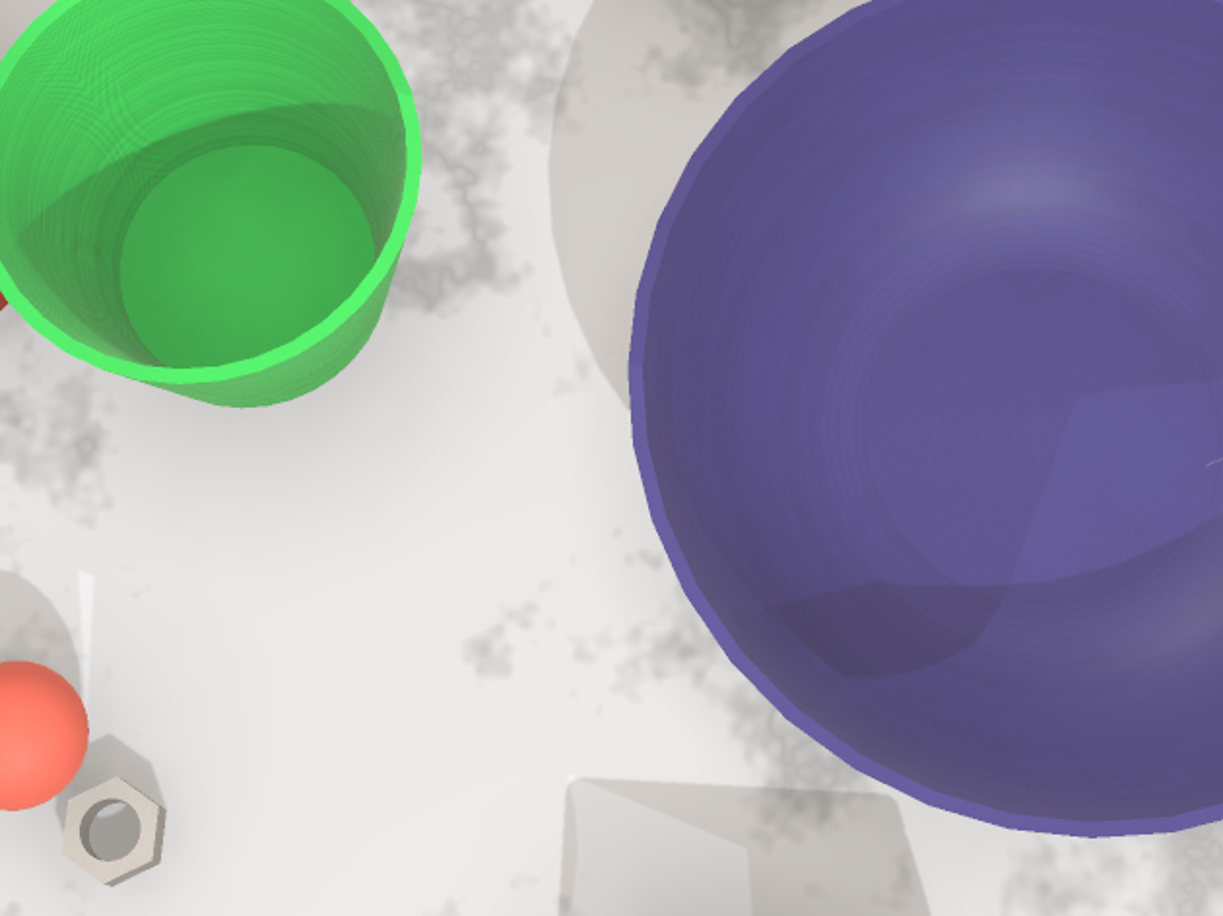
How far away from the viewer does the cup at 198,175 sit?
24.7 inches

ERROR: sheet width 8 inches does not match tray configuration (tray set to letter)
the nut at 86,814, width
0.9 inches

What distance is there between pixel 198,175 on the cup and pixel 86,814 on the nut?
5.7 inches

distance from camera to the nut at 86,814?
22.8 inches

